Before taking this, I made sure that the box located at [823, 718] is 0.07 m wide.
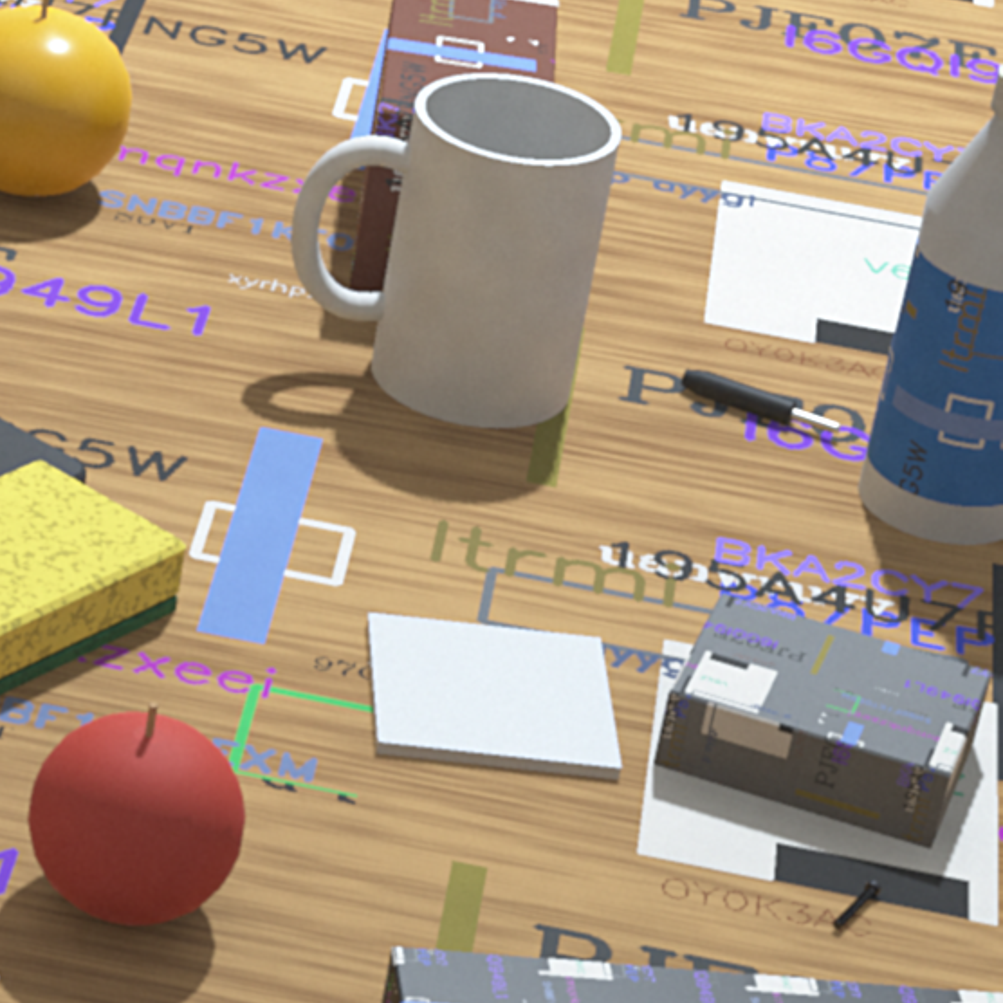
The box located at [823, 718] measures 0.07 m across.
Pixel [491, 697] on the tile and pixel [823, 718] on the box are 0.08 m apart.
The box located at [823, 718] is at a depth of 1.03 m.
